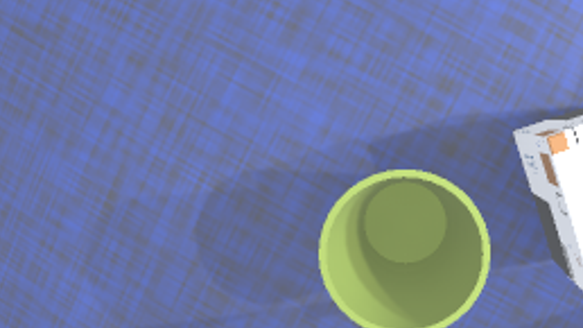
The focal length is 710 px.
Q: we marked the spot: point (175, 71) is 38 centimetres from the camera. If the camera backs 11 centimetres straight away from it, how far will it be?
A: 49 centimetres.
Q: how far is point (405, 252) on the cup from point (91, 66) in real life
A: 20 centimetres.
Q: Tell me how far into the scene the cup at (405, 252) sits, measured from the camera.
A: 36.3 centimetres.
